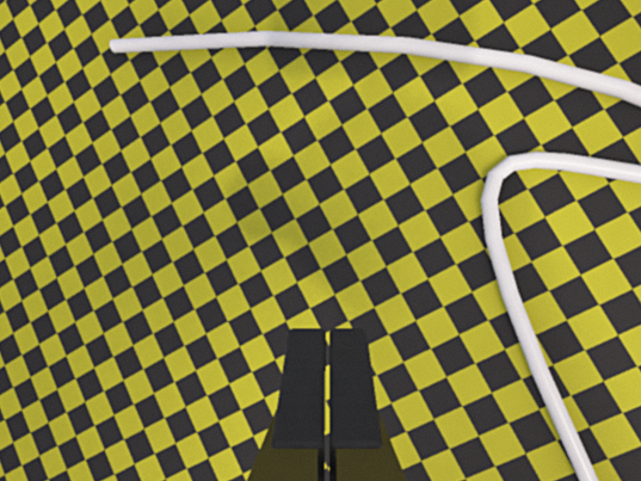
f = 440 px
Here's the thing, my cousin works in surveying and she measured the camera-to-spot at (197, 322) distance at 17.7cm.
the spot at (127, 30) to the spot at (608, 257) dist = 20.6cm
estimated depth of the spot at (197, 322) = 17.7cm
